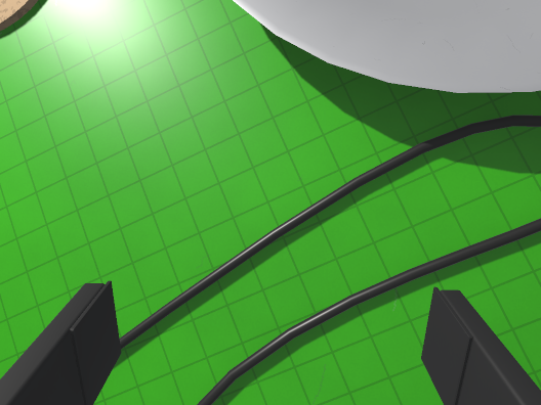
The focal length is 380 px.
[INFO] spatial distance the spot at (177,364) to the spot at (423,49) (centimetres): 15.9
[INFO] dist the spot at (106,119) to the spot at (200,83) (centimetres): 4.8
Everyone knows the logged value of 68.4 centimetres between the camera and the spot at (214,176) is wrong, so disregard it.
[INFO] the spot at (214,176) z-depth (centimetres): 16.8
